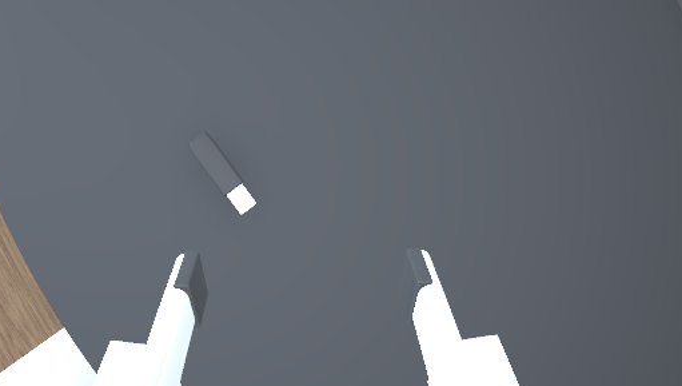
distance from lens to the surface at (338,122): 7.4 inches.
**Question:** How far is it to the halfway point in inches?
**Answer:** 3.7 inches

